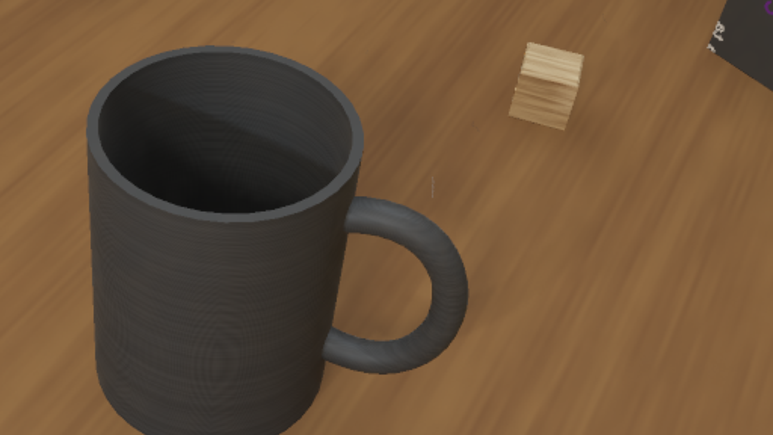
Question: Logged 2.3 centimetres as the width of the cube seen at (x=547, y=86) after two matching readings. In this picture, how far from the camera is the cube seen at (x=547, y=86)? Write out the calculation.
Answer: Actual size = 2.3 cm (from the question)
Opposite edges: (519, 79), (576, 93)
Size in the image = √((576 - 519)² + (93 - 79)²) = 59 px
Focal length ≈ 1120 px
Distance from the camera = focal length · actual size / size in the image = 1120 · 2.3 / 59 = 43.7 cm
